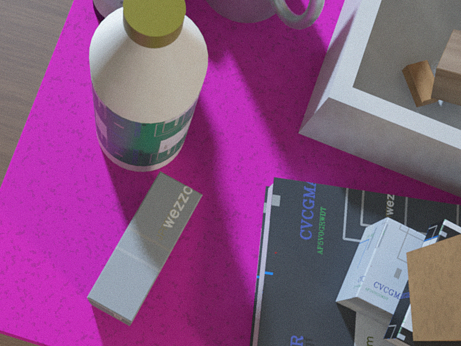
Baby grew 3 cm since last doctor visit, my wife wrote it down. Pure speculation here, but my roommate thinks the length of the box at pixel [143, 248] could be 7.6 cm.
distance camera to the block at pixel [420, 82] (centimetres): 50.9
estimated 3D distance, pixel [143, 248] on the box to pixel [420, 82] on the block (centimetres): 25.4
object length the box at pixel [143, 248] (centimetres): 9.1
